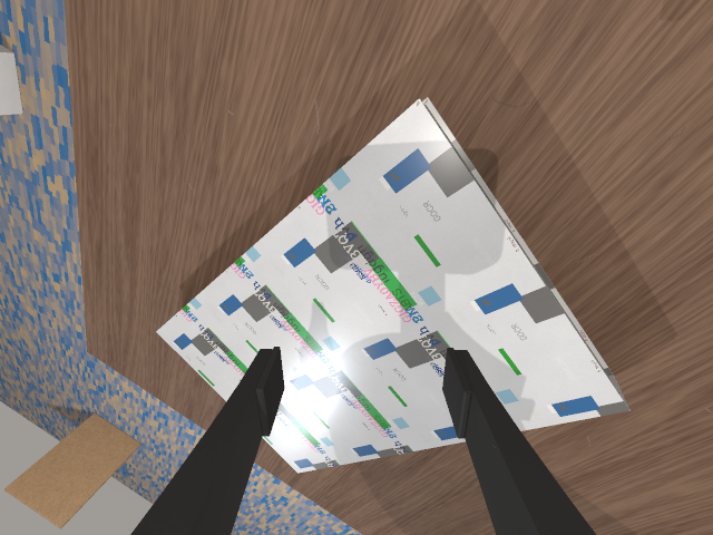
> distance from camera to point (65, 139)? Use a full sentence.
The distance between the lens and point (65, 139) is 55.3 inches.
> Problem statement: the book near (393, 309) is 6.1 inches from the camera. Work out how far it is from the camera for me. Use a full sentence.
The distance between the lens and the book near (393, 309) is 6.1 inches.
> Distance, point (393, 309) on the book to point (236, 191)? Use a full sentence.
As the crow flies, point (393, 309) on the book to point (236, 191) is 4.2 inches.
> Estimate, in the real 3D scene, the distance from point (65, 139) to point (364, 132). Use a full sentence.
Measured point to point, point (65, 139) and point (364, 132) are 73.4 inches apart.
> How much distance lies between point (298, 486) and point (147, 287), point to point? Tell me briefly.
Straight-line distance, point (298, 486) to point (147, 287): 9.2 inches.
